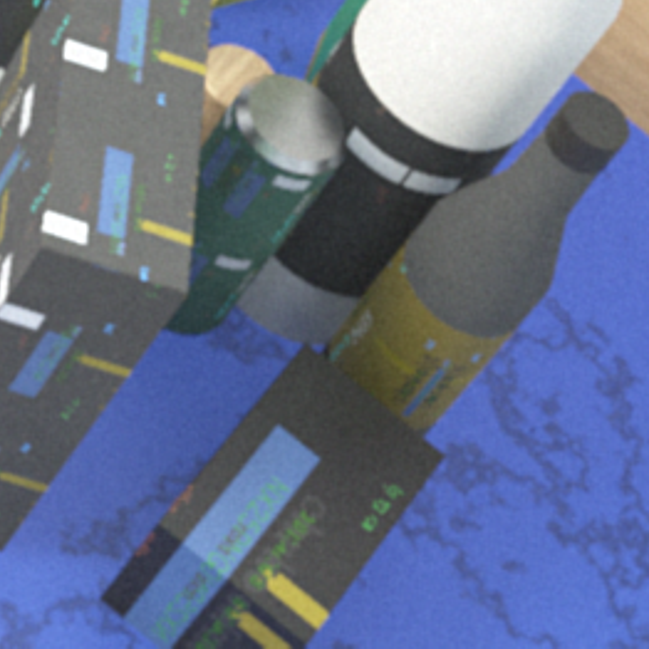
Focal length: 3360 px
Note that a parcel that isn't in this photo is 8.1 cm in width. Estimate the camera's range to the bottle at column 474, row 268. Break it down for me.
Real size ≈ 5.9 cm
Edges: (436, 204), (547, 292)
Apparent size = sqrt((547 - 436)^2 + (292 - 204)^2) = 142 px
Distance from the camera = focal length * real size / apparent size = 3360 * 5.9 / 142 = 139.6 cm
